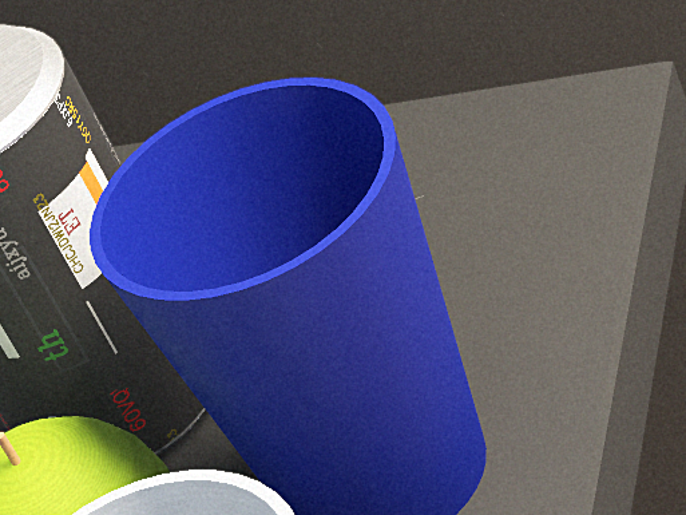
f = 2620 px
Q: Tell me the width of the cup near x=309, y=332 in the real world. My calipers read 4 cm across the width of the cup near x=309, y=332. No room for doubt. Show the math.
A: Real size ≈ 4.0 cm (as stated)
Answer: 4.0 cm
